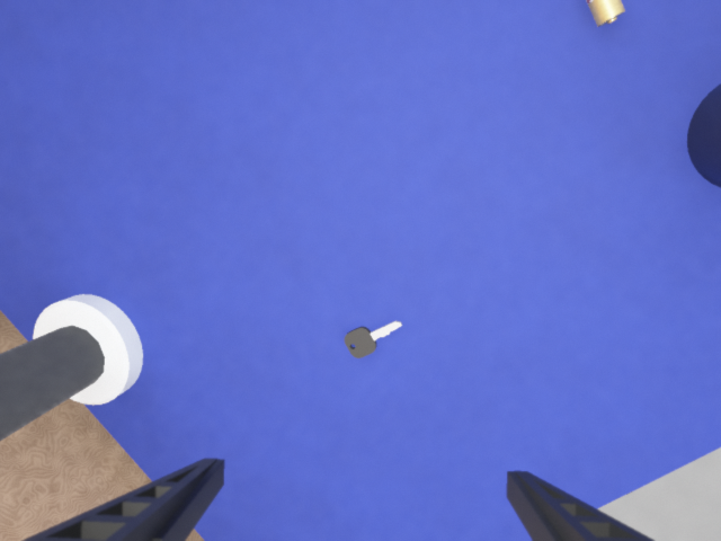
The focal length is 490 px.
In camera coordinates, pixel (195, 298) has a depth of 0.378 meters.
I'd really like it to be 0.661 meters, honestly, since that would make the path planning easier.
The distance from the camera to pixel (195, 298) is 0.378 meters.
